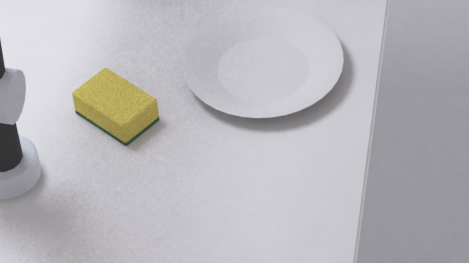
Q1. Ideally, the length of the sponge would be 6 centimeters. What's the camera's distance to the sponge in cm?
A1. 218

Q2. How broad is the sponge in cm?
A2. 7

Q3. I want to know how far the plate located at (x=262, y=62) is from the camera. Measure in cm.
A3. 227

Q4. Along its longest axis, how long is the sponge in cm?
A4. 11

